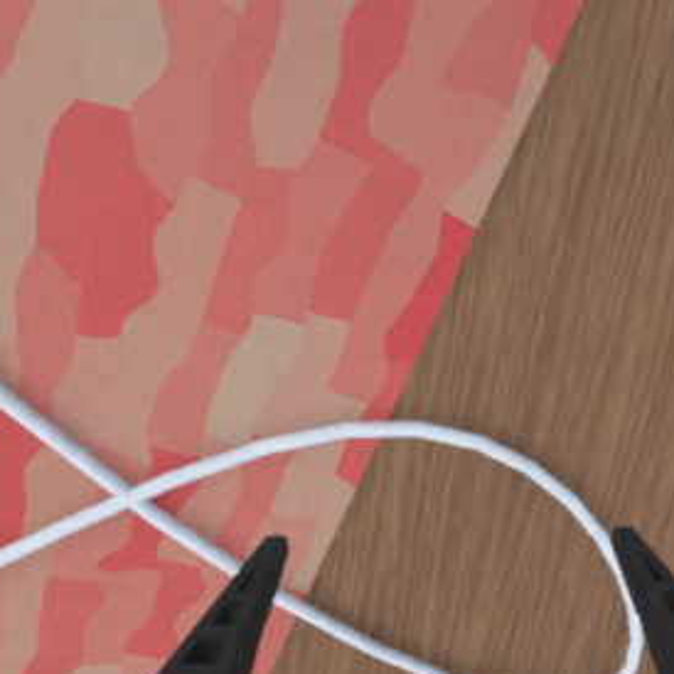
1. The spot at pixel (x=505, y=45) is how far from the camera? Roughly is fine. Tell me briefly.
It's about 18 centimetres away.
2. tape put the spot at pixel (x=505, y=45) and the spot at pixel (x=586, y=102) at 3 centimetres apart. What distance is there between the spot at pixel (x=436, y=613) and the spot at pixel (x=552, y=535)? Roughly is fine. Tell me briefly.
6 centimetres
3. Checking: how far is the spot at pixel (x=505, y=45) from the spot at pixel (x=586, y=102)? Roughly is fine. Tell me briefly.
No need to estimate: it's 3 centimetres.
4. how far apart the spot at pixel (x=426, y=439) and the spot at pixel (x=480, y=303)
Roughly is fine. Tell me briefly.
5 centimetres
